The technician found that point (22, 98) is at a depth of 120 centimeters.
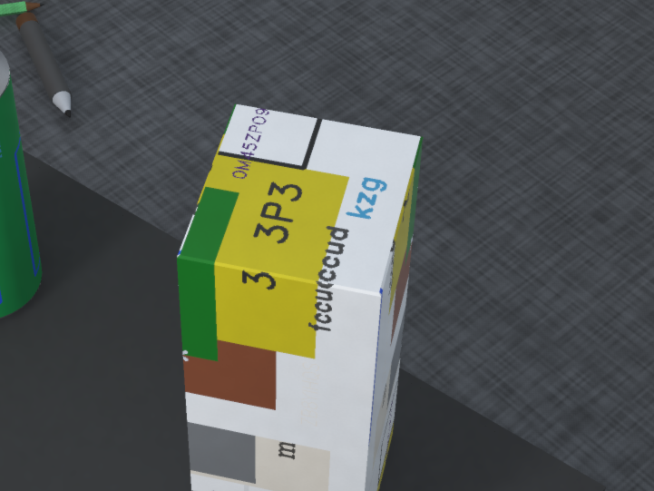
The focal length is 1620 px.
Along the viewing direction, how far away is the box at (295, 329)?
That's 55.7 centimeters.
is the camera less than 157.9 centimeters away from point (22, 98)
yes
